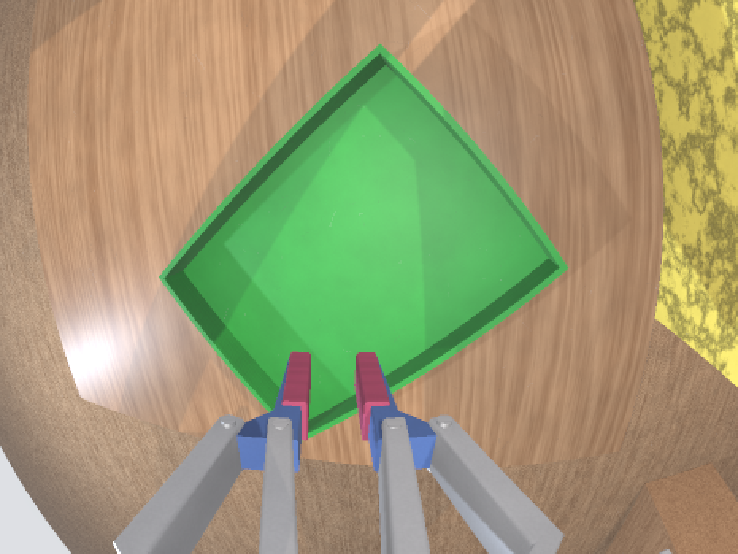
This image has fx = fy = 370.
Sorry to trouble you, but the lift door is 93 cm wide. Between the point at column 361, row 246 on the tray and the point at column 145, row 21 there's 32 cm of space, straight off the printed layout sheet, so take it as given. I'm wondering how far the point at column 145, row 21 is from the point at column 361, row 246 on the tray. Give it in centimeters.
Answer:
32 cm
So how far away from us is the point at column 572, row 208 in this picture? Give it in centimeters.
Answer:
24.4 cm
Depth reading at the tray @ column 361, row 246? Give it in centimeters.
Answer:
27.8 cm
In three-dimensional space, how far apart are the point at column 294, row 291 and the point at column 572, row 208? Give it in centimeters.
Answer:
23 cm
